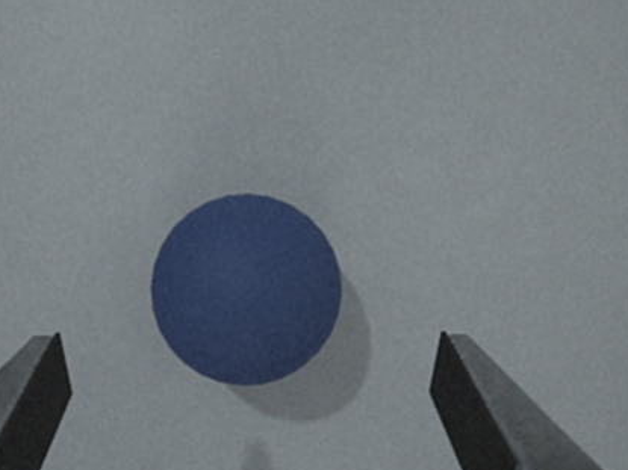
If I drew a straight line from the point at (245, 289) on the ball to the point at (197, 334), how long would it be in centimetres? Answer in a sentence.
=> A straight line from the point at (245, 289) on the ball to the point at (197, 334) would be 2.1 cm long.
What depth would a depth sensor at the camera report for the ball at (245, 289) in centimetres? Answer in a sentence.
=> Seen from the camera, the ball at (245, 289) lies at a depth of 15 cm.
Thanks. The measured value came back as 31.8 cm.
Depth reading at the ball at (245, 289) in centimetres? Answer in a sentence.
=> The camera sees the ball at (245, 289) at a depth of 31.8 cm.
